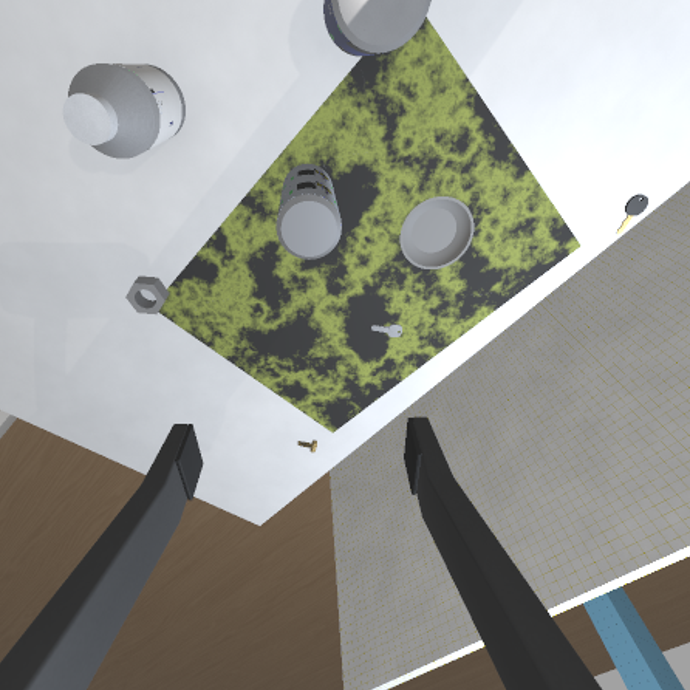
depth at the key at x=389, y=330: 21.8 in
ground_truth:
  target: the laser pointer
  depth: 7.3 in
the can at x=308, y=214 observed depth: 13.2 in
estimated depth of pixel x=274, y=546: 89.2 in
